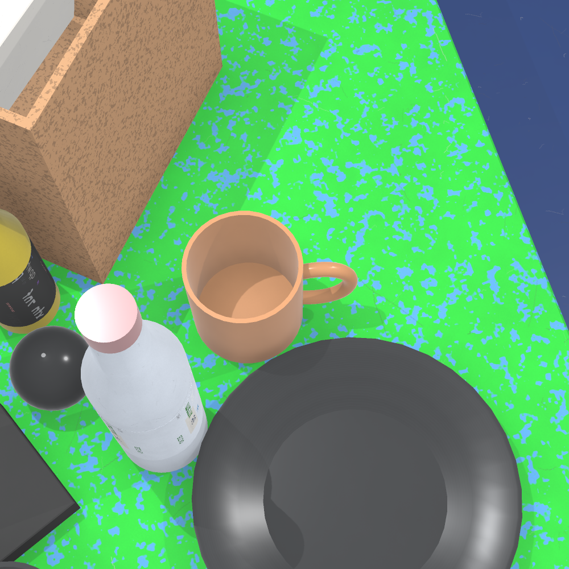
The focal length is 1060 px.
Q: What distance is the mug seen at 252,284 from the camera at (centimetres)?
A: 75.3 cm
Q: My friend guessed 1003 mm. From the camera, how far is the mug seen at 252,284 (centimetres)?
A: 75.3 cm
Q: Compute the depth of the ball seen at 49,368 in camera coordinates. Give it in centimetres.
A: 67.9 cm
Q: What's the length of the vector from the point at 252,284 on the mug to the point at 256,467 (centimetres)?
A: 13.2 cm
